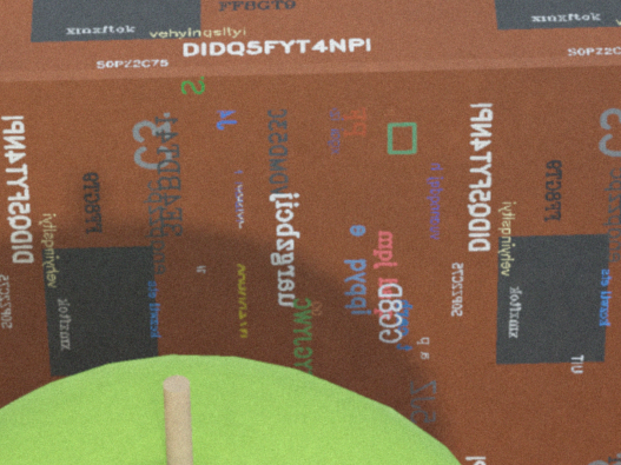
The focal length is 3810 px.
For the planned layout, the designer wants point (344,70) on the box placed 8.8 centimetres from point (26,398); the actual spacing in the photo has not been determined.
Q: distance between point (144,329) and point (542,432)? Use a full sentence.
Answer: The Euclidean distance from point (144,329) to point (542,432) measures 5 centimetres.
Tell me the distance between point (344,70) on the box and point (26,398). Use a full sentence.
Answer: Going straight from point (344,70) on the box to point (26,398) covers 6.6 centimetres.
